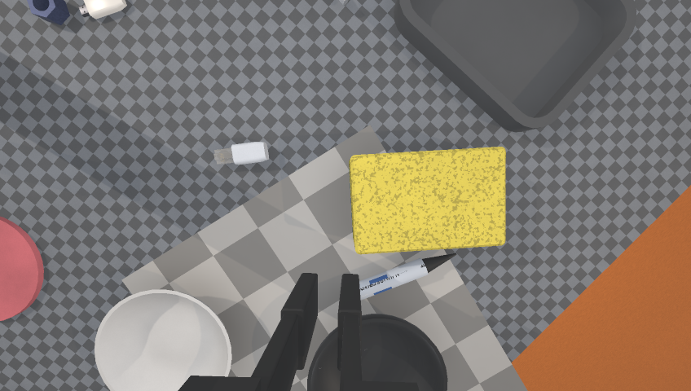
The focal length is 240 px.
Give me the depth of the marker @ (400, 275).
Approximately 20.4 cm.

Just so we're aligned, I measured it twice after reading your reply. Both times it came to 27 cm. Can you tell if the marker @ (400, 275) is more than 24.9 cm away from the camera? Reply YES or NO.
YES

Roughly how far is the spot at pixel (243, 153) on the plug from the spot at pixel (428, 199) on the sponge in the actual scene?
19.9 cm

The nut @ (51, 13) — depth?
That's 24.5 cm.

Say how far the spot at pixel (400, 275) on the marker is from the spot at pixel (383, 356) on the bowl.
11 cm

